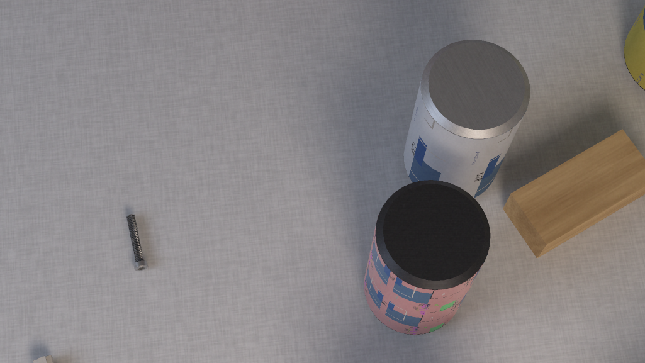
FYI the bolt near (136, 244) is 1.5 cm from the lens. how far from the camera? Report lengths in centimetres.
About 75.3 cm, going by the photo. Is 1.5 cm a typo?
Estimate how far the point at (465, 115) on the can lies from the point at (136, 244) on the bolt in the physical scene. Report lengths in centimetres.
approximately 24.2 cm
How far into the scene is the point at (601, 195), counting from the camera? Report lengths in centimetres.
approximately 74.8 cm
